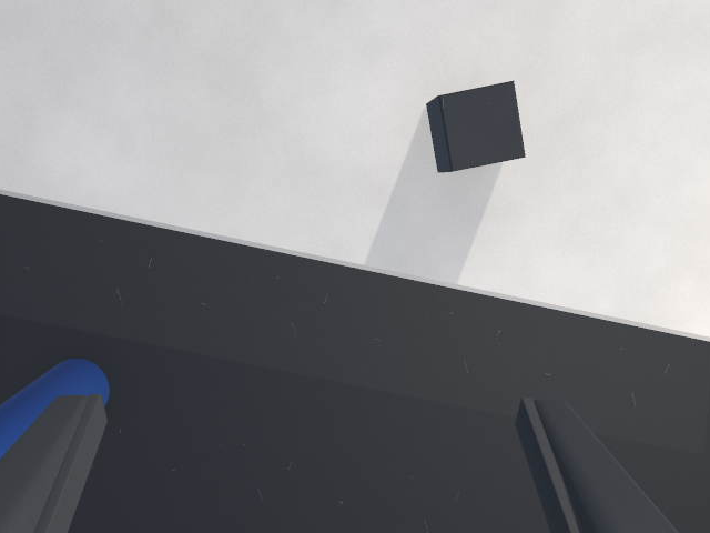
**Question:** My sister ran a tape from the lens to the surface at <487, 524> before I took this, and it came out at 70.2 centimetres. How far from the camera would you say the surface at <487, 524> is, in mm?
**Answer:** The camera is 702 mm from the surface at <487, 524>.

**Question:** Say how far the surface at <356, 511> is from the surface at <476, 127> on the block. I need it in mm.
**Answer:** 612 mm

